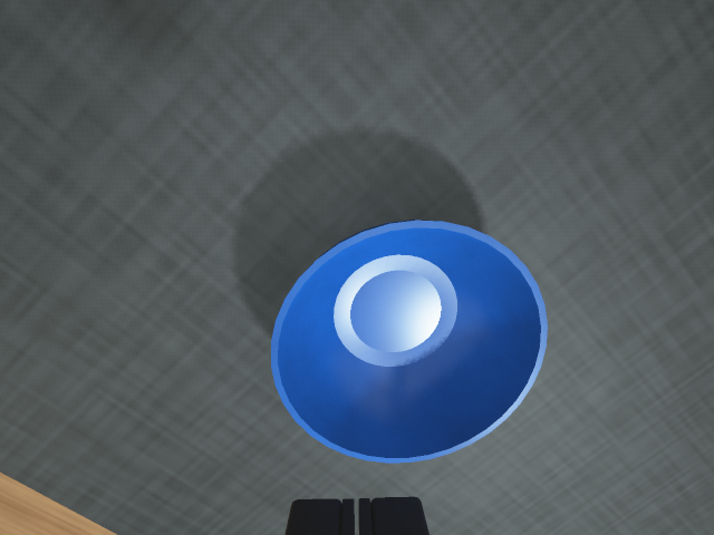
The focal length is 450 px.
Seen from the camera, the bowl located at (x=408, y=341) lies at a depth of 242 mm.
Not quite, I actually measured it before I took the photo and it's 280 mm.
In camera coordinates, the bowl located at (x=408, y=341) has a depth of 280 mm.
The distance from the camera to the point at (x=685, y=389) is 322 mm.
